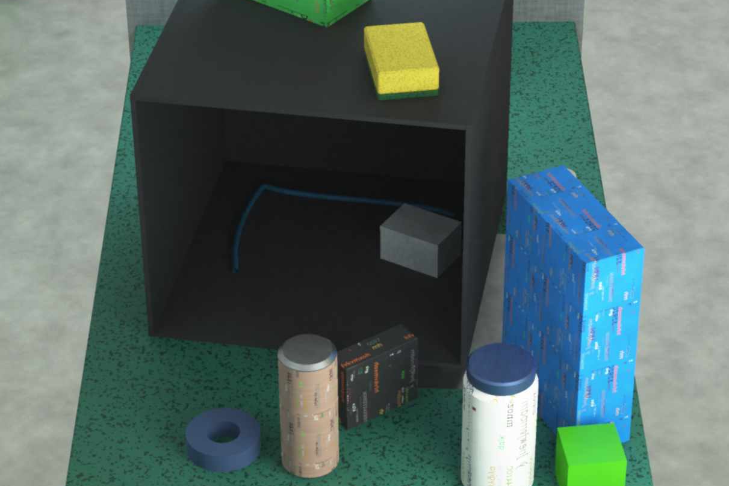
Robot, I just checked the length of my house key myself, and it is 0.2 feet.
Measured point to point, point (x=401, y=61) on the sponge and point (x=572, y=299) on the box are 0.9 feet apart.
